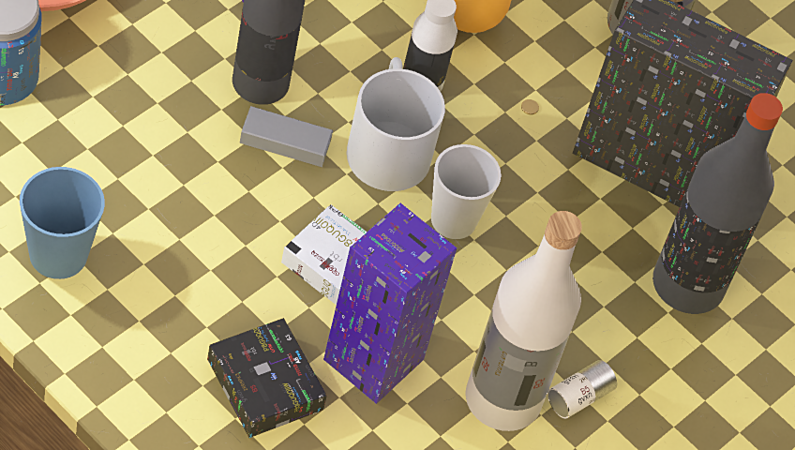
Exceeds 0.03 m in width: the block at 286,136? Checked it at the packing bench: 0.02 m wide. no
